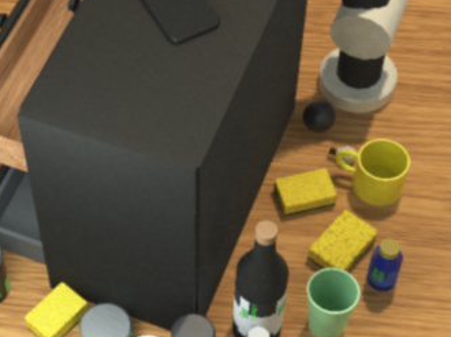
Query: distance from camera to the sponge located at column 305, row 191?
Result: 1.99 m
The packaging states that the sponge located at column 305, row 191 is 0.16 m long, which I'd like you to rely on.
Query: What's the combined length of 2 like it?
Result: 0.32 m
